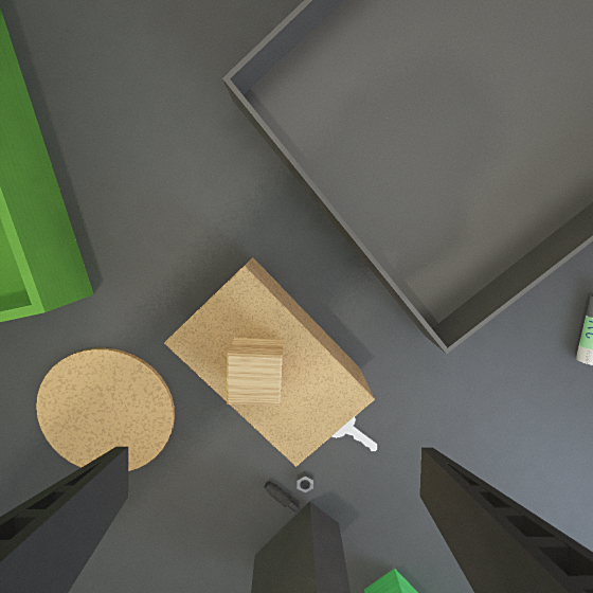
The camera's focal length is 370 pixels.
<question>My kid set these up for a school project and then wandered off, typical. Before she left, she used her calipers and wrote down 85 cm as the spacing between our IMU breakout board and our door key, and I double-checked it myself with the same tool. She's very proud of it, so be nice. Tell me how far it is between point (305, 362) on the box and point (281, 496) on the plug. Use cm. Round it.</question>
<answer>14 cm.</answer>
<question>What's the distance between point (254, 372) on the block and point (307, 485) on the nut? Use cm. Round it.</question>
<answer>16 cm.</answer>
